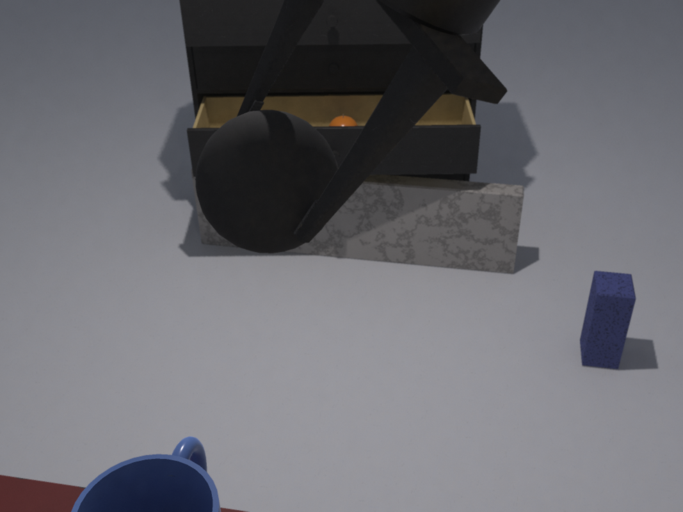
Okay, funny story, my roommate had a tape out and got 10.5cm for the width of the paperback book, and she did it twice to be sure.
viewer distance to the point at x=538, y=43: 355cm
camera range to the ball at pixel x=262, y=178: 28.7cm
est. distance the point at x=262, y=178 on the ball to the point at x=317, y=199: 2.3cm
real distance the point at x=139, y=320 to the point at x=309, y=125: 179.1cm
